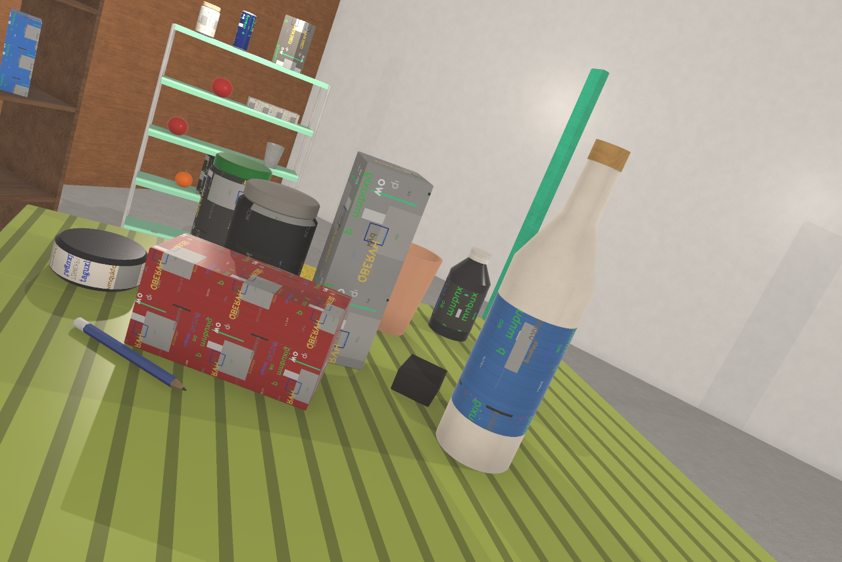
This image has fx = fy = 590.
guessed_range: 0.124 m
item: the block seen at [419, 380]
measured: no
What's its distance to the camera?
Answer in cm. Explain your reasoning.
Physical size ≈ 4.6 cm
Edge pixels: (398, 369), (439, 389)
Size in pixels = sqrt((439 - 398)^2 + (389 - 369)^2) = 46 px
Depth = focal length * physical size / size in pixels = 590 * 4.6 / 46 = 59.0 cm
